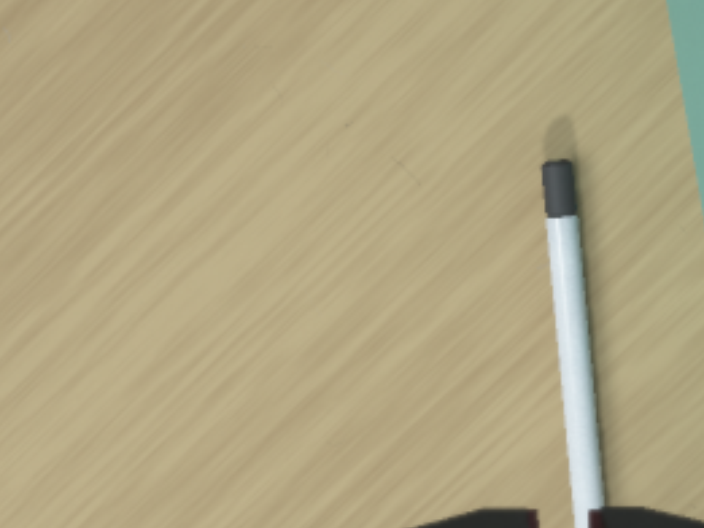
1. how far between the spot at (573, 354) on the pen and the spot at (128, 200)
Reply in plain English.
In the real scene, the spot at (573, 354) on the pen and the spot at (128, 200) are separated by 11.3 centimetres, point to point.
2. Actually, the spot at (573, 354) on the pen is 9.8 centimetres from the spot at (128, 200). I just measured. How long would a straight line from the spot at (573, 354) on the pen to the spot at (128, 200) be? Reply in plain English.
Between the spot at (573, 354) on the pen and the spot at (128, 200), the distance is 9.8 centimetres.
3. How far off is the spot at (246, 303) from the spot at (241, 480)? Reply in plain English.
The spot at (241, 480) and the spot at (246, 303) are 3.8 centimetres apart.
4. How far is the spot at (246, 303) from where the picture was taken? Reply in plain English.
The spot at (246, 303) sits 24.6 centimetres from the camera.
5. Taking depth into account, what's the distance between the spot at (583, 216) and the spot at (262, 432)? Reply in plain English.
The distance from the spot at (583, 216) to the spot at (262, 432) is 8.2 centimetres.
